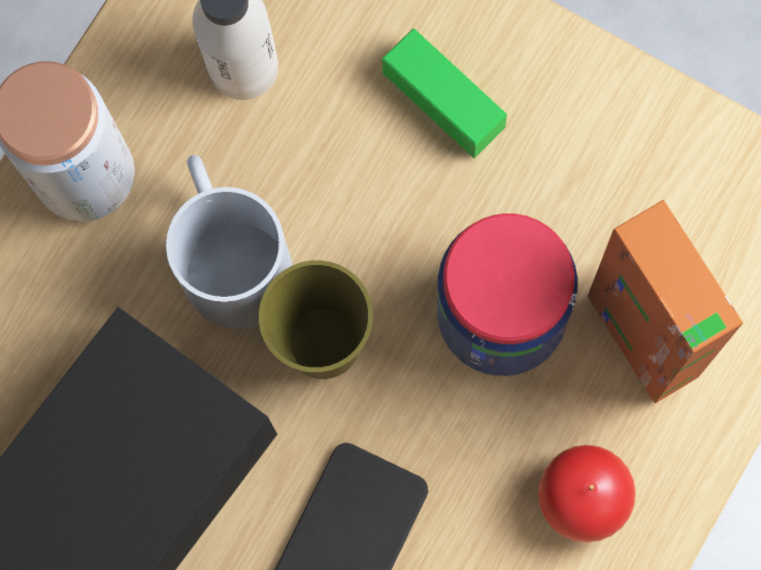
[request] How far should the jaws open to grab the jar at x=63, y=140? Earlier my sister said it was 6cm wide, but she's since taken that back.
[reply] roughly 7cm
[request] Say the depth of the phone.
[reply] The phone sits about 129cm away.
